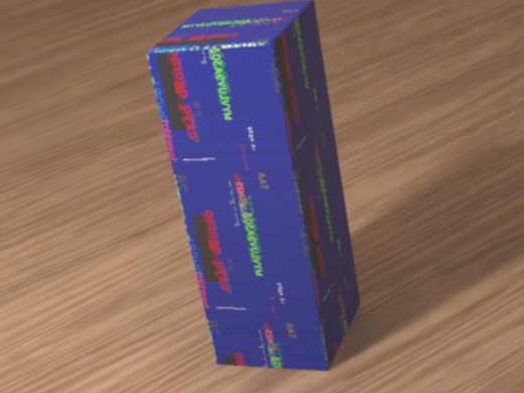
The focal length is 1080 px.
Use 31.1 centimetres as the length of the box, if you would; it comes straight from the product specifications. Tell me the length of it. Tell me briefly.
It's 31.1 centimetres long.
